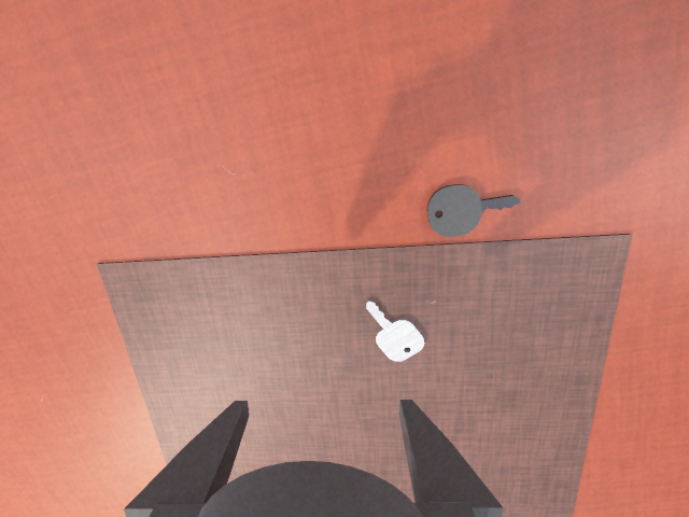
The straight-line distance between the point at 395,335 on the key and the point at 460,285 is 4.6 cm.
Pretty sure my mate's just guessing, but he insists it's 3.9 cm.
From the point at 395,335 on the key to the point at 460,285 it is 4.6 cm.
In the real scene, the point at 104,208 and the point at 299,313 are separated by 12.3 cm, point to point.
